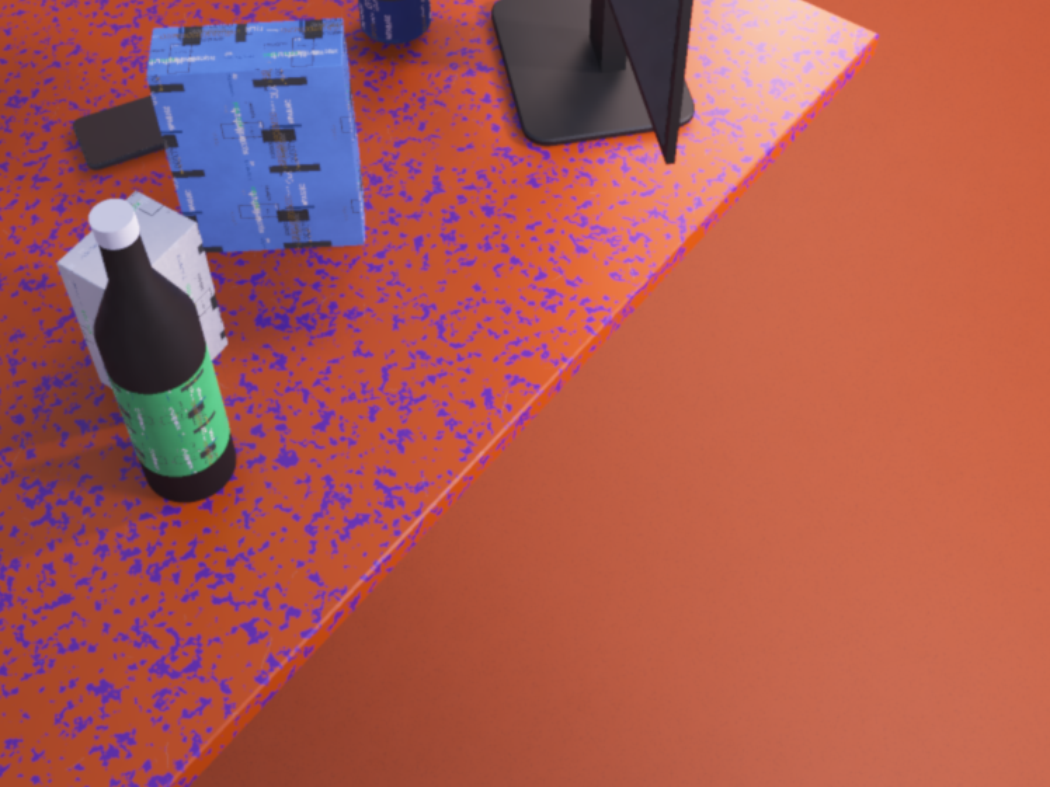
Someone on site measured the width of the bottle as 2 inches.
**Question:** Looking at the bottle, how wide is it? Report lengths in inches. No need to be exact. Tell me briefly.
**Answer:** That's given as 2 inches.

